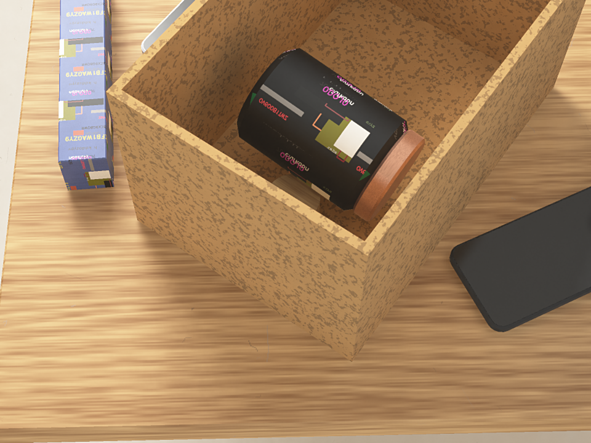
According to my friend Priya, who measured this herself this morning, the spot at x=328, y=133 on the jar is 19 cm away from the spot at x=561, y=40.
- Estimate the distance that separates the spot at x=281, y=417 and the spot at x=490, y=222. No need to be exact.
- about 21 cm
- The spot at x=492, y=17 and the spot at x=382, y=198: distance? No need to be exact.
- about 20 cm
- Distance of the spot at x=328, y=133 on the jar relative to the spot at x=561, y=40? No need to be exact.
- 19 cm
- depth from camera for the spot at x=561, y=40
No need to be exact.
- about 78 cm
